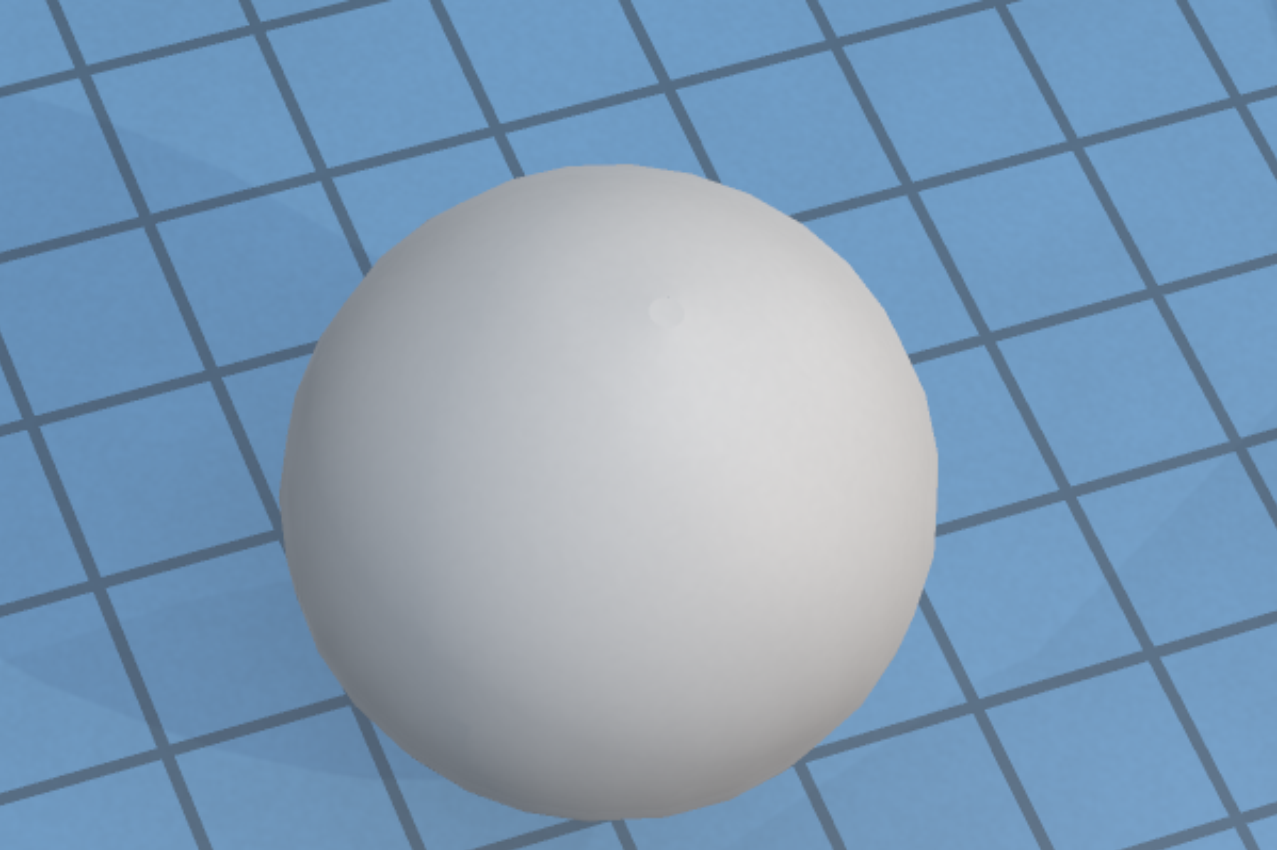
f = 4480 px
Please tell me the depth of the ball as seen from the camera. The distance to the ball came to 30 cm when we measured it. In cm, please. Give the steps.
Distance from the camera = 30.0 cm (your figure)
No estimate is needed, so the answer is 30.0 cm.
